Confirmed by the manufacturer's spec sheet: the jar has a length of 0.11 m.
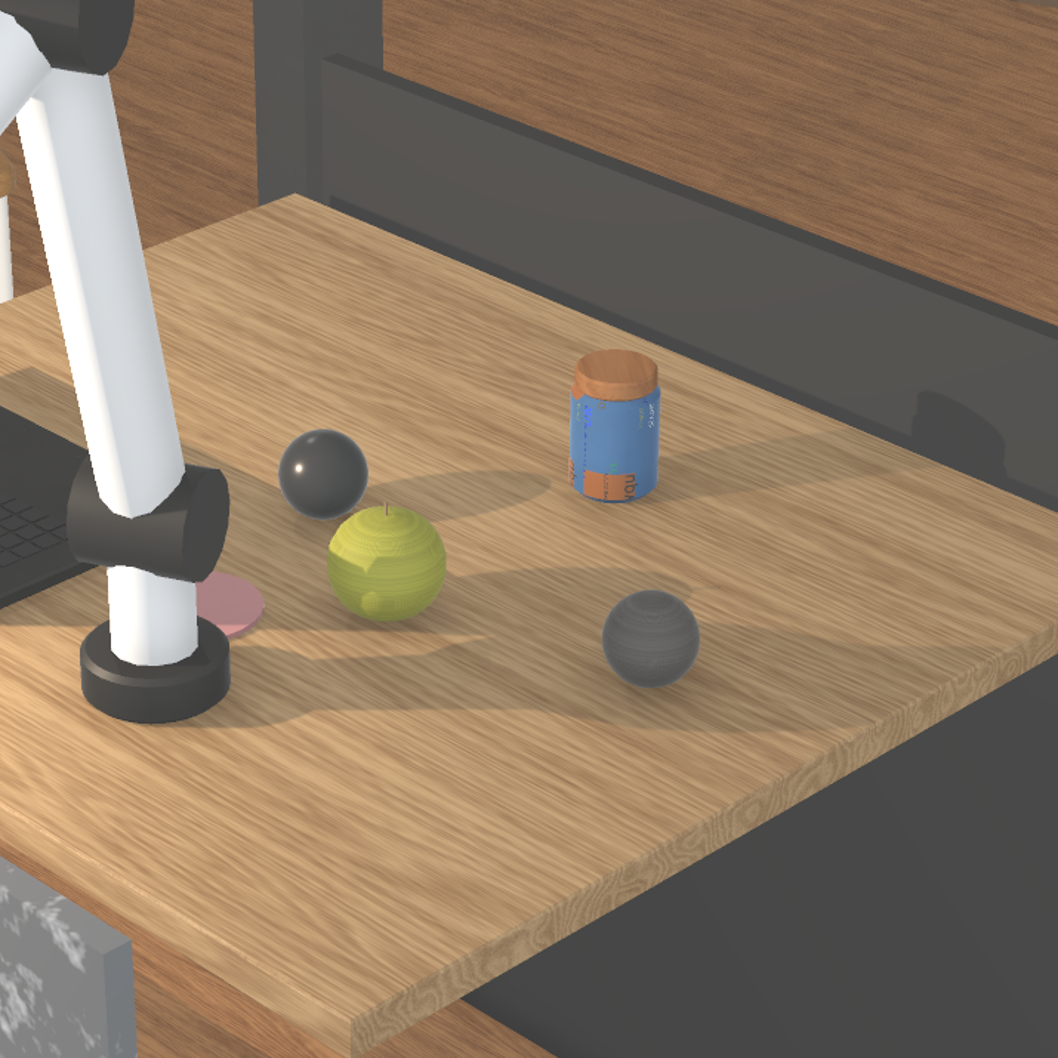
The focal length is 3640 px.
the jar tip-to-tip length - 0.11 m
